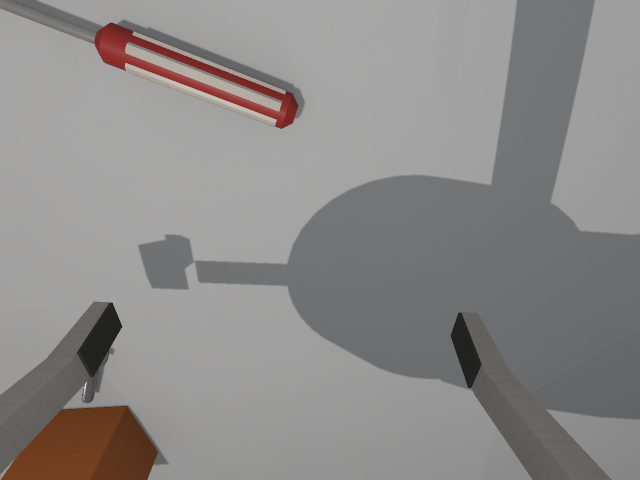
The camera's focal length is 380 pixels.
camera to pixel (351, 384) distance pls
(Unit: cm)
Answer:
Roughly 20.5 cm.
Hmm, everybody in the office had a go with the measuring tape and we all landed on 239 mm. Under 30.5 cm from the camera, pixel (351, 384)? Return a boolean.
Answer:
True
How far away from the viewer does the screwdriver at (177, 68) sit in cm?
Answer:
The camera is 12.8 cm from the screwdriver at (177, 68).
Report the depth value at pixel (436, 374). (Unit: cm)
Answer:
That's 23.1 cm.
